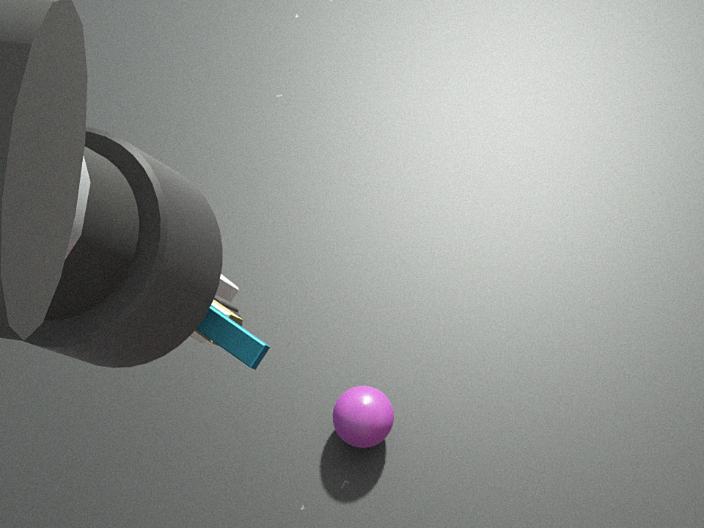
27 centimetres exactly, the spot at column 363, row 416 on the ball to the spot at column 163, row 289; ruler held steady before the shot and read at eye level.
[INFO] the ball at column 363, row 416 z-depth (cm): 105.6
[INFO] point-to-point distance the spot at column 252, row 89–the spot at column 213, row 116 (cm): 3.1
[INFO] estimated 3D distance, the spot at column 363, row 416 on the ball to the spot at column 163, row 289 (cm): 27
